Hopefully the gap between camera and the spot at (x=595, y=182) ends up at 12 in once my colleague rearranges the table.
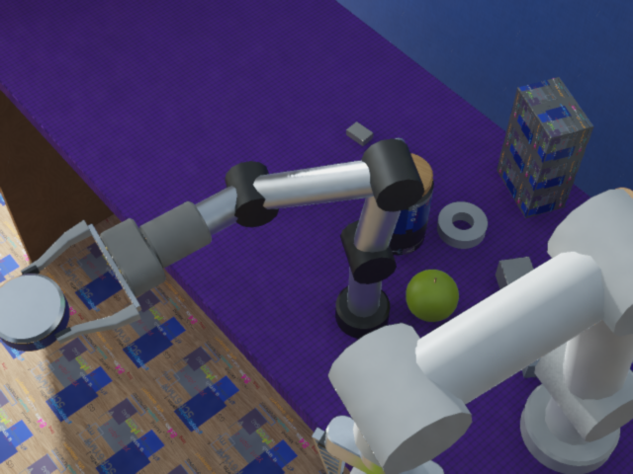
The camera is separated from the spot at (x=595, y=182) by 75 in.
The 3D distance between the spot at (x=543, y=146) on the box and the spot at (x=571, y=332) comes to 20 in.
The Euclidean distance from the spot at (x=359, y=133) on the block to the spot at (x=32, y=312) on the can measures 24 in.
